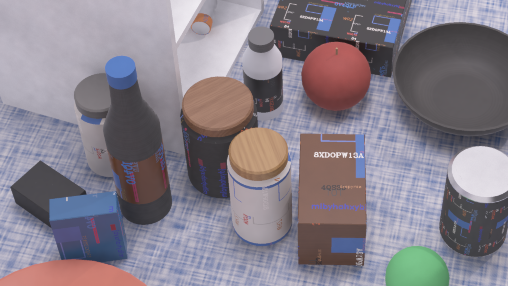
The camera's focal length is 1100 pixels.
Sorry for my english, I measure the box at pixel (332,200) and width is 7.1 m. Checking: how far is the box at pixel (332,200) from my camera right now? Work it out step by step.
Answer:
7.1 m can't be right, so I'll go by the picture.
Physical size ≈ 7.1 cm
Endpoints: (298, 199), (365, 199)
Apparent size = 365 - 298 = 67 px
Depth = focal length * physical size / apparent size = 1100 * 7.1 / 67 = 116.6 cm
